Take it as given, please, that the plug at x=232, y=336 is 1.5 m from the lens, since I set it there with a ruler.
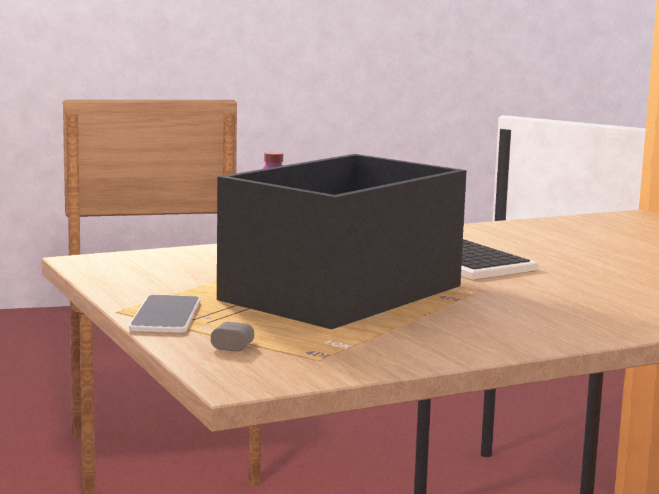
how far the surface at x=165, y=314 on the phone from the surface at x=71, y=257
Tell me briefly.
Straight line: 0.39 m.

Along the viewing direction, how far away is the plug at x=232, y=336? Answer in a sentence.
That's 1.5 m.

